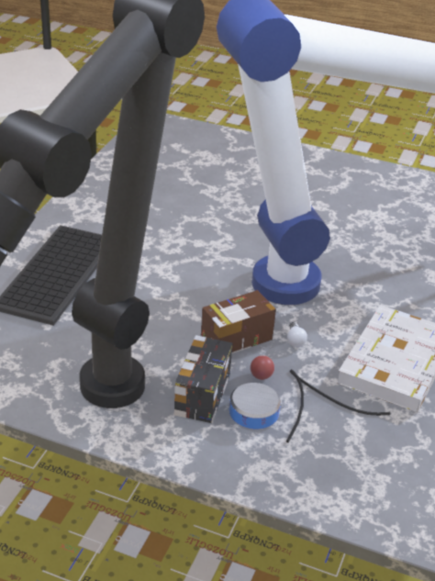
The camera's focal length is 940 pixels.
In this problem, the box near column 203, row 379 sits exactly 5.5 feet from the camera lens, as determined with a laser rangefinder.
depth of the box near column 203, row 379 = 5.5 feet.
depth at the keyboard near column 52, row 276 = 6.6 feet.
